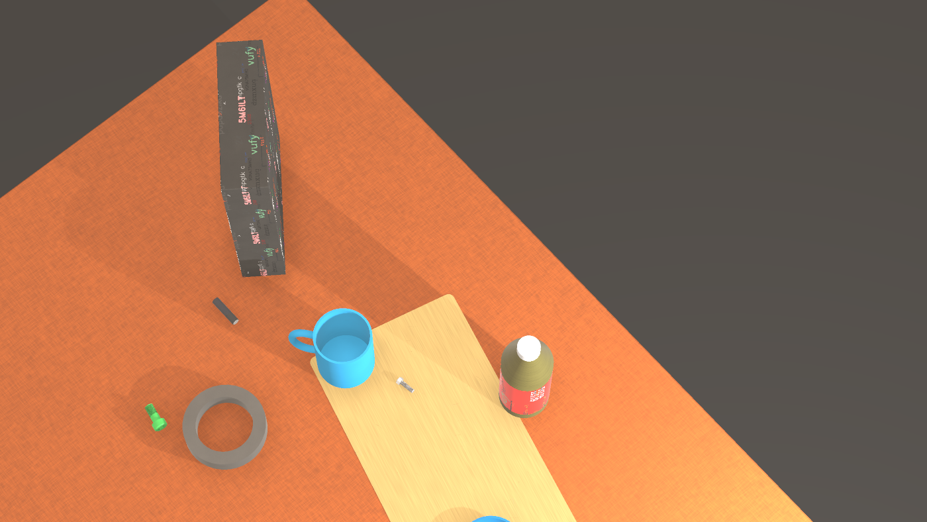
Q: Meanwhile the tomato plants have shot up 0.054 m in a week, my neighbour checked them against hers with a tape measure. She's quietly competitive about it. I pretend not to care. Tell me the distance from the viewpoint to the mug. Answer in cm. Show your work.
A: Real span ~ 10.3 cm
Endpoints: (318, 320), (369, 375)
Apparent span = sqrt((369 - 318)**2 + (375 - 320)**2) = 75 px
Focal length ~ 2010 px
Depth = focal length * real span / apparent span = 2010 * 10.3 / 75 = 276.0 cm
